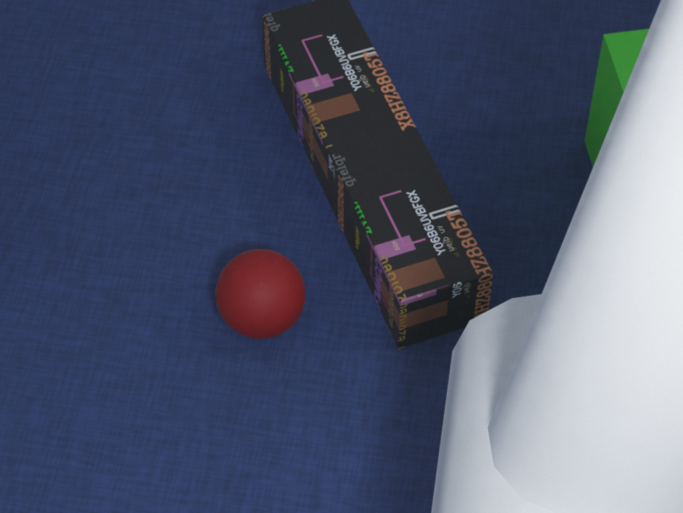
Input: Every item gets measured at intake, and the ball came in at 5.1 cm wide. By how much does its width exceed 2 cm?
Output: 3.1 cm
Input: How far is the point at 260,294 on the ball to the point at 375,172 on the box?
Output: 10.9 cm
